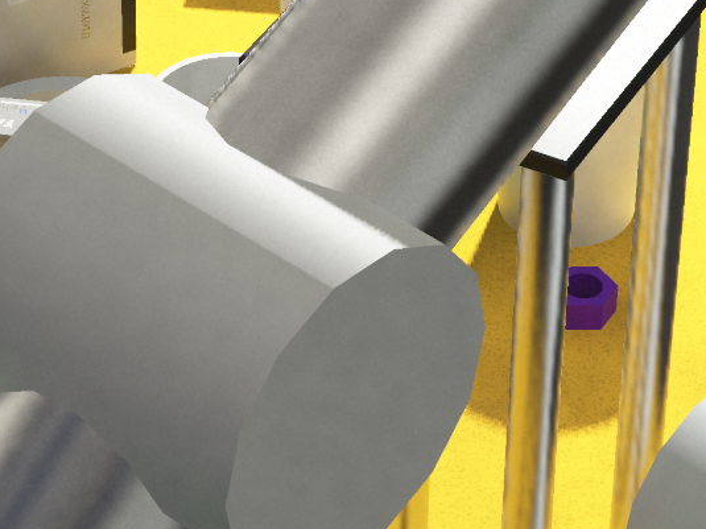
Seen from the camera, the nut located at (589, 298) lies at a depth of 65.9 in.
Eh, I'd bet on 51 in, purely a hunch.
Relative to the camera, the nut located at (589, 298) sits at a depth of 65.9 in.
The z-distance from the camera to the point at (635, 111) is 66 in.
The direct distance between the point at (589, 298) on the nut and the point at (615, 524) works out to 7.8 in.
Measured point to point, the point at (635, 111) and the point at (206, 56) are 7.2 in apart.
